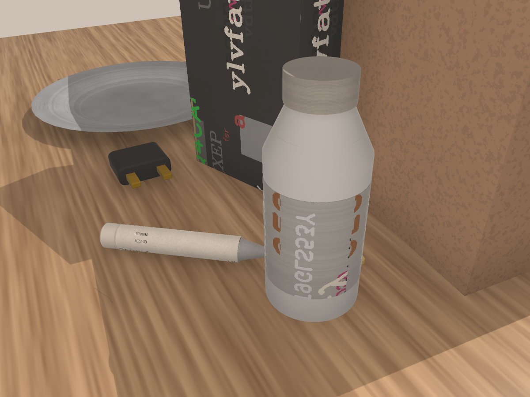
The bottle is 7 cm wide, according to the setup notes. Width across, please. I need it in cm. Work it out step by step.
True size ~ 7.0 cm (as stated)
No estimate is needed, so the answer is 7.0 cm.
